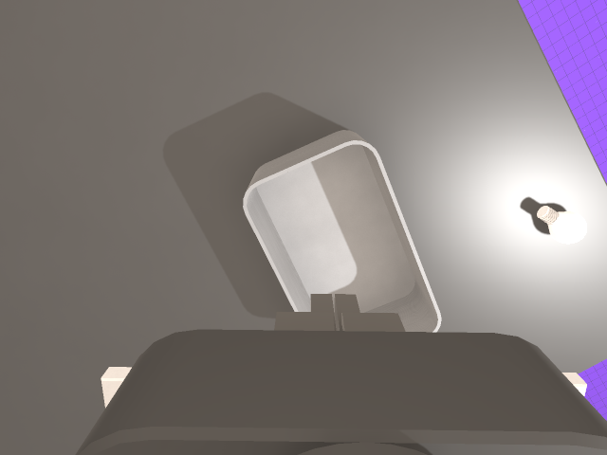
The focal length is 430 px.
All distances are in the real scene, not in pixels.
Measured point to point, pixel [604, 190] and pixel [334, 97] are 0.243 metres apart.
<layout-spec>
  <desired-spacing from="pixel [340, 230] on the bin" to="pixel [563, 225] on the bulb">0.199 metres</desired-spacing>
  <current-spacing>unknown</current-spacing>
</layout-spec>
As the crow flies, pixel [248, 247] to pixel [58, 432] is 0.282 metres.
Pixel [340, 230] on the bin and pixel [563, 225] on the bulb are 0.181 metres apart.
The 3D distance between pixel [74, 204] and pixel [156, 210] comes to 0.068 metres.
